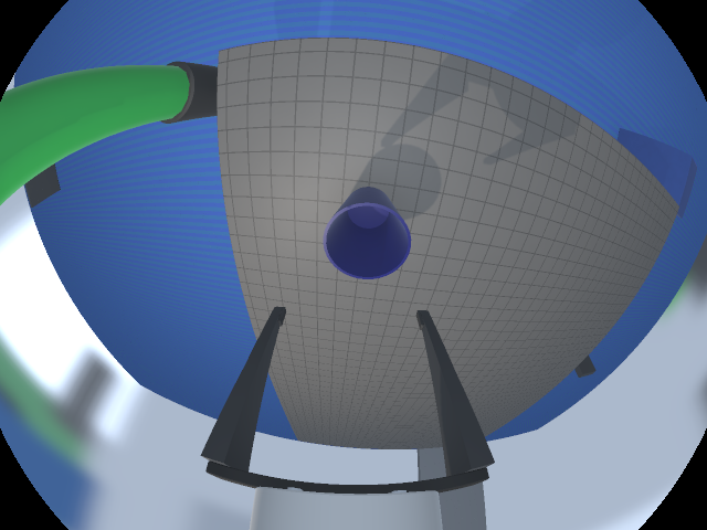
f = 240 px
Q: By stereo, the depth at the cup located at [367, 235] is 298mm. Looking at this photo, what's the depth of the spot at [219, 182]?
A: 927mm
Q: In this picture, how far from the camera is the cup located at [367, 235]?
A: 298mm
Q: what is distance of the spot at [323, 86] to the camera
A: 214mm
